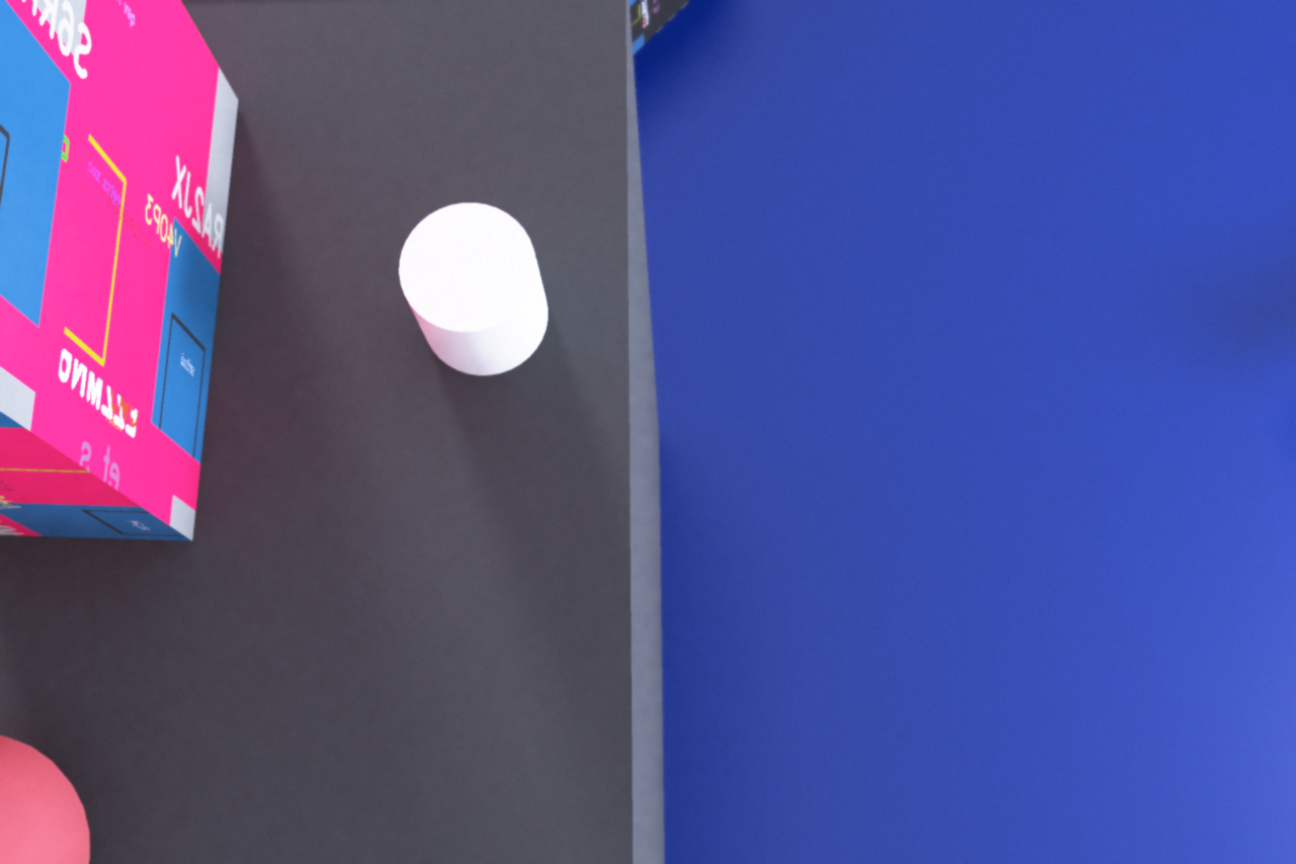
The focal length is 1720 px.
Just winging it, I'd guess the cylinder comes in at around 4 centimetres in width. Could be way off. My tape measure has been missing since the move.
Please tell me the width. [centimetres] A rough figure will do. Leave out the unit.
2
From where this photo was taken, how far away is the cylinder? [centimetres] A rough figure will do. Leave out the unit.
30
